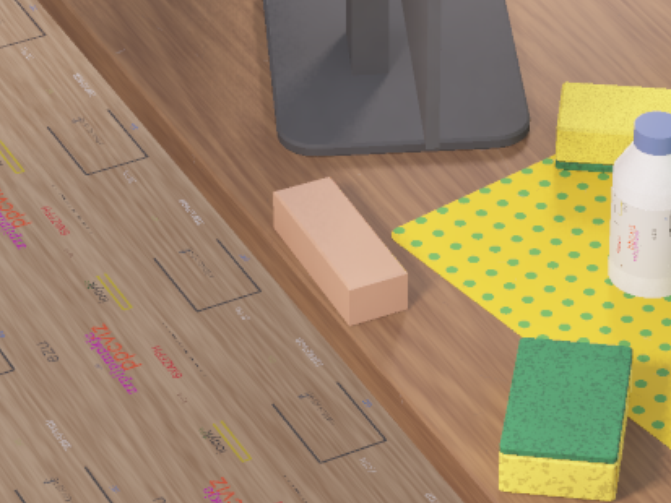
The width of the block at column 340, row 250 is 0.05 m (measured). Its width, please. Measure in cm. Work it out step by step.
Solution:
Real size ~ 5.0 cm (given)
Answer: 5.0 cm
